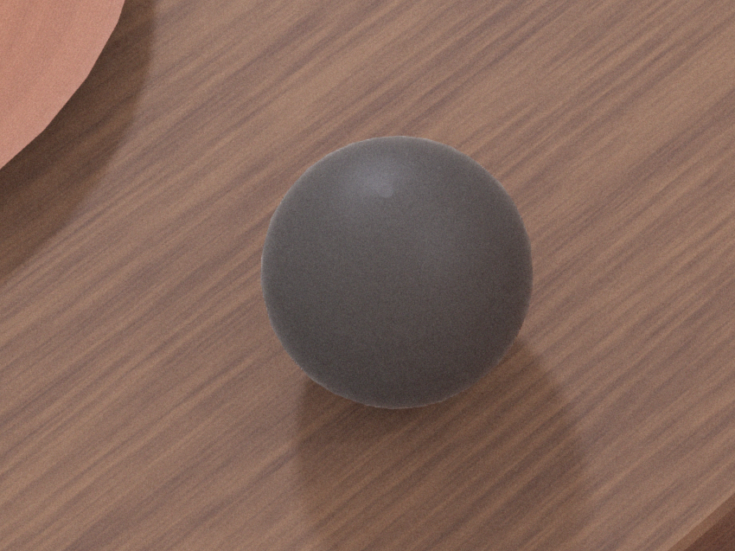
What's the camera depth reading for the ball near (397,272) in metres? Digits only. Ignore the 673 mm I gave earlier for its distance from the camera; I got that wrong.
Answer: 0.524
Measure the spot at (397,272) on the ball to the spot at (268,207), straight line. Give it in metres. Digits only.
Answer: 0.097
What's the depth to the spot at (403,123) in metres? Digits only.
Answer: 0.626
